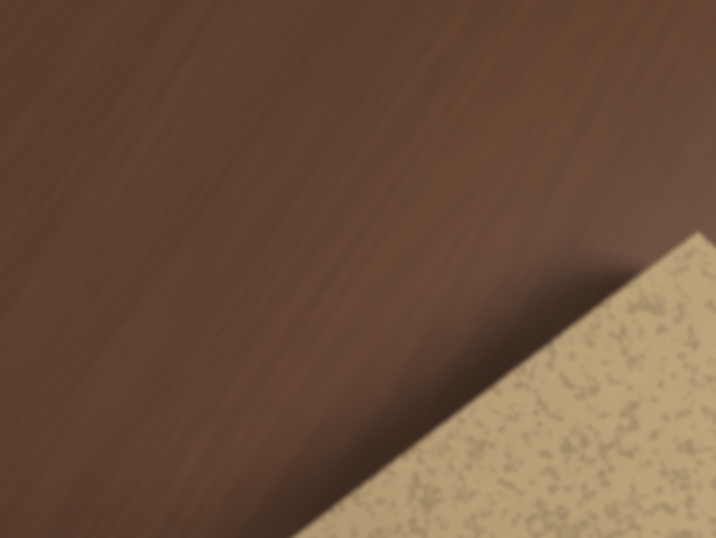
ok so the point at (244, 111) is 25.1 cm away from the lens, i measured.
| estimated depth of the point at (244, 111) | 25.1 cm |
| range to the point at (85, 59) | 26.7 cm |
